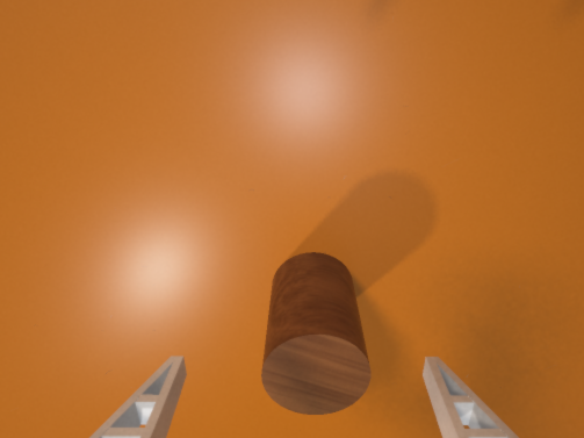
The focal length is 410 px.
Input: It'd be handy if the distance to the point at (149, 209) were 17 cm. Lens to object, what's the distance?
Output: 22 cm
